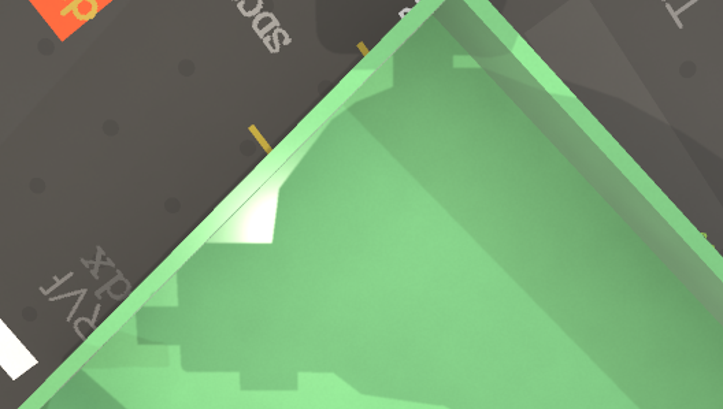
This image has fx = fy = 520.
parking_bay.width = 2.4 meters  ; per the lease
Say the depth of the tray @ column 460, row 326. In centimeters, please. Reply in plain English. About 15 cm.
